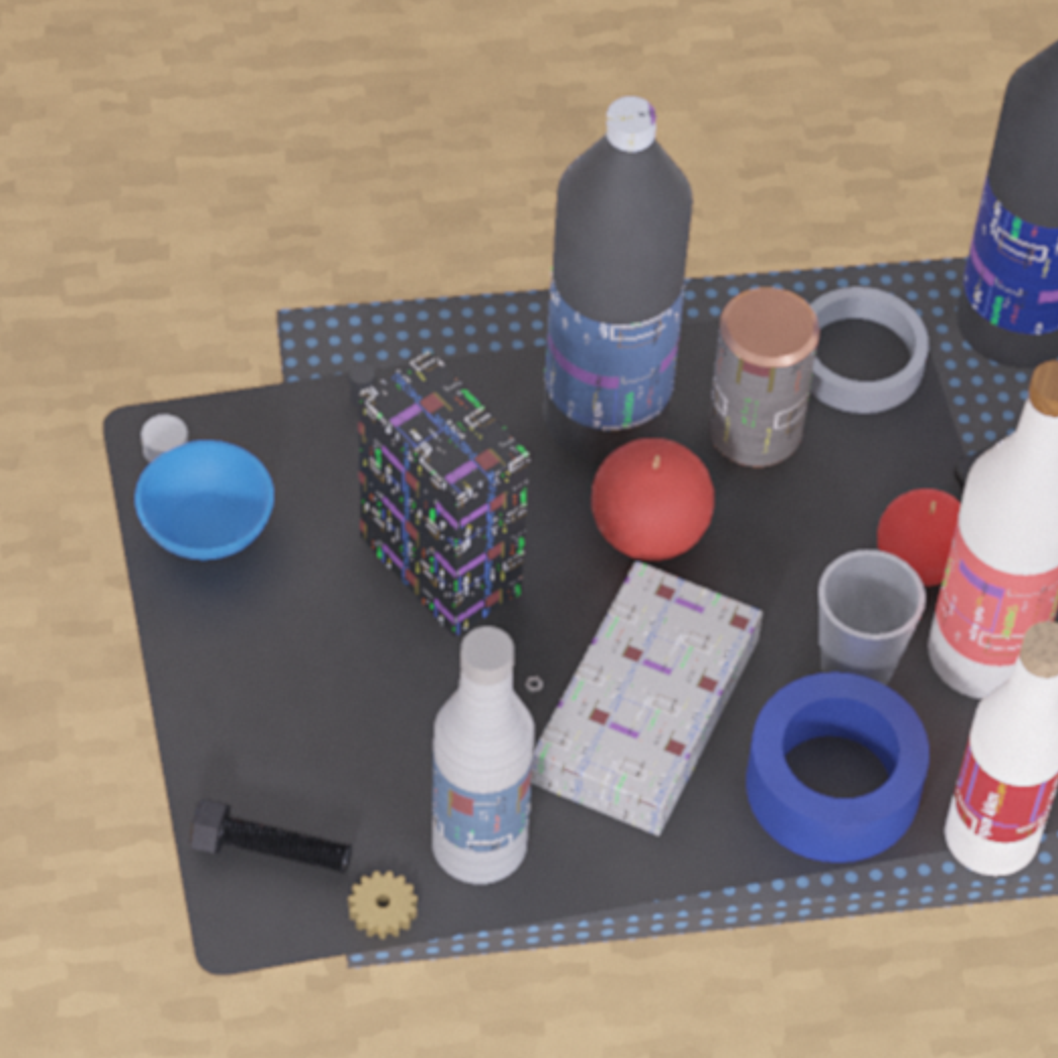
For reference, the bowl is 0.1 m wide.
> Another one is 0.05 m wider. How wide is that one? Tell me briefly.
It works out to 0.15 m.
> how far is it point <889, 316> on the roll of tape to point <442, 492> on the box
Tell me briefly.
0.48 m
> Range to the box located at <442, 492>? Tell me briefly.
It's 2.39 m away.
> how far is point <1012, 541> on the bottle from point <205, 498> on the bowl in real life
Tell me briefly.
It comes to 0.62 m.
